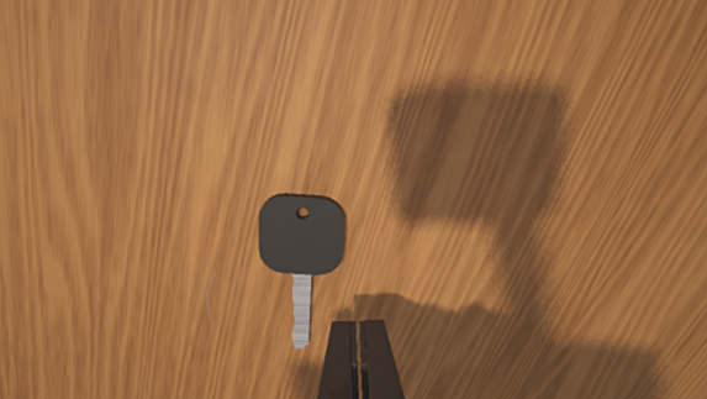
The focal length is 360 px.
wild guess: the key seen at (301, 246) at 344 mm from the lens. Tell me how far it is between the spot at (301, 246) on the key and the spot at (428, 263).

Around 44 mm, point to point.

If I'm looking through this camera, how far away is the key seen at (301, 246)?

Estimated at 117 mm.

